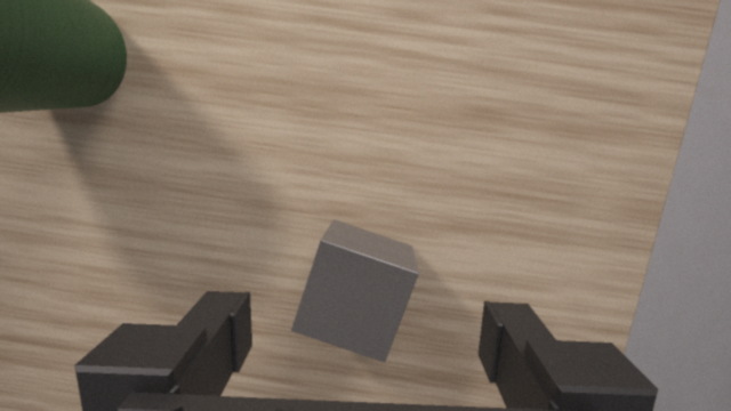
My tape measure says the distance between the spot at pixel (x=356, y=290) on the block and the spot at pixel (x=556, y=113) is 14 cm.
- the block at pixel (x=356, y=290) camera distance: 18.1 cm
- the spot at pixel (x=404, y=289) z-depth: 18 cm
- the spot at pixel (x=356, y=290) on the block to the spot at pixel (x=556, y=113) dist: 14 cm
